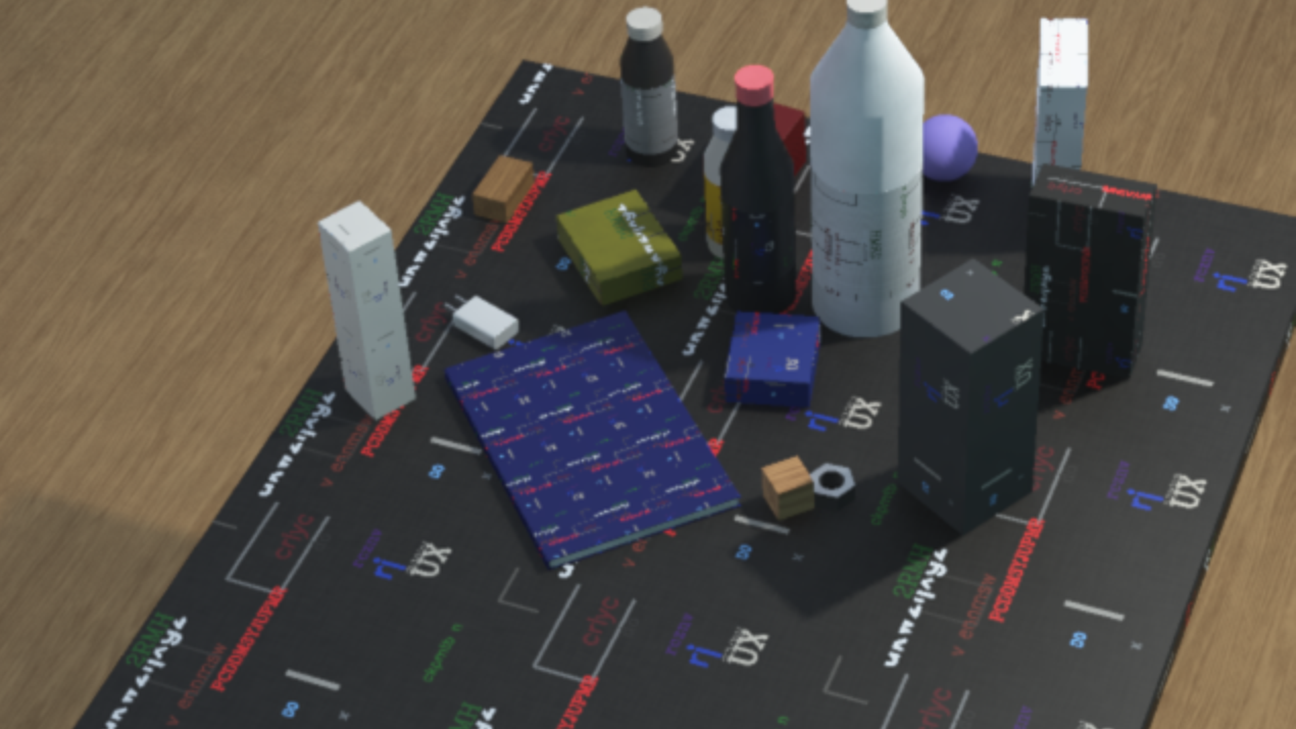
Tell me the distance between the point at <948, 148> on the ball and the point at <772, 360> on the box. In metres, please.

0.28

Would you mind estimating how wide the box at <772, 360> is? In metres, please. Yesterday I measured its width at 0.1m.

0.1

